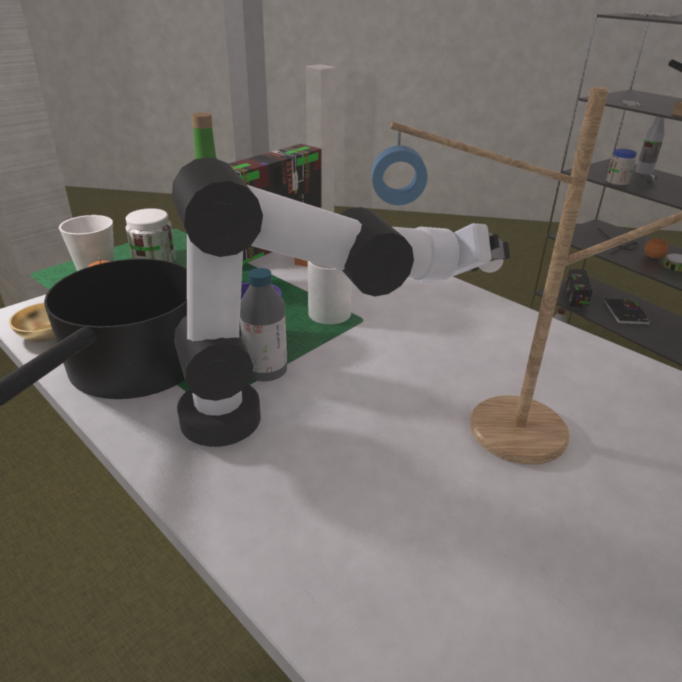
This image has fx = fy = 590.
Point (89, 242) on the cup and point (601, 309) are 195.3 cm apart.
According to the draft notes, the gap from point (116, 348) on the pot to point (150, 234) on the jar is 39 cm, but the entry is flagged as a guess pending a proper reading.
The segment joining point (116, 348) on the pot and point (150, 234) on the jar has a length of 39.4 cm.
